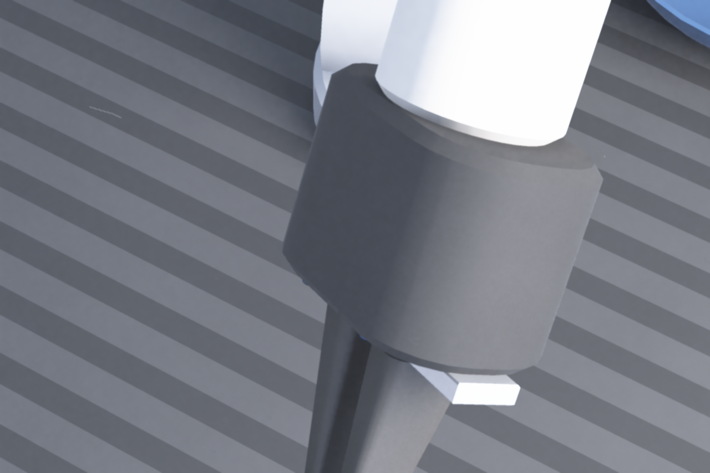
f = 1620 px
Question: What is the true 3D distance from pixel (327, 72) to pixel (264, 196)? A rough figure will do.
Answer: 3 inches

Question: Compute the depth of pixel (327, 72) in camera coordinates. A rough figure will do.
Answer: 31 inches

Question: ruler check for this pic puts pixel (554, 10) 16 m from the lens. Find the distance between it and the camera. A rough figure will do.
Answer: I think there's been a mix-up: it looks like 16 inches, not 16 m.

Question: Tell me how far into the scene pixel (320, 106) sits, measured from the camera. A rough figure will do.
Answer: 31 inches

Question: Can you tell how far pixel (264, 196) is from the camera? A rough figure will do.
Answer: 31 inches

